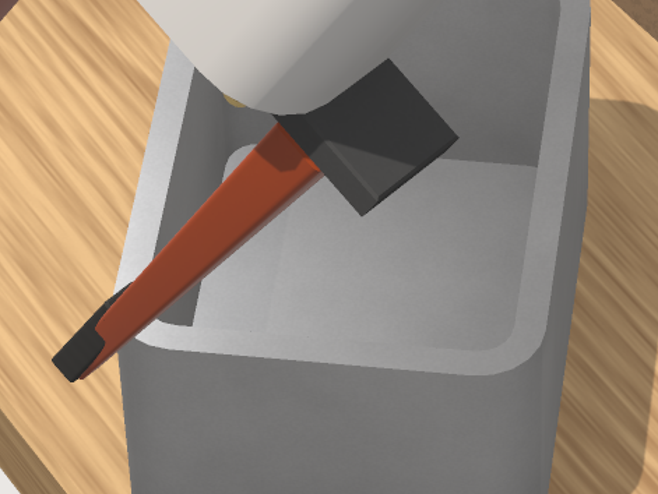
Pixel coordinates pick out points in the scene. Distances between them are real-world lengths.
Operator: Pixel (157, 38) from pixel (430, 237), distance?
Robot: 9.5 cm
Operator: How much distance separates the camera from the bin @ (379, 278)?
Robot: 107.1 cm
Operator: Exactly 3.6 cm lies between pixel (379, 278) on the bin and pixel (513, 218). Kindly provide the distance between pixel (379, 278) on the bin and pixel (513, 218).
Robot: 3.6 cm
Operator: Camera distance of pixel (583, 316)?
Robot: 106.8 cm
